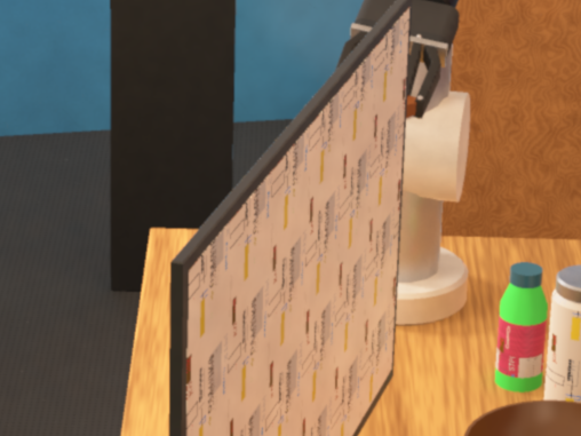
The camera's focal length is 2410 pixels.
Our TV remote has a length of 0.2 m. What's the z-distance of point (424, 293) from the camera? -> 2.34 m
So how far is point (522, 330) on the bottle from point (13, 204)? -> 2.88 m
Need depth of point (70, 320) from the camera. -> 4.48 m
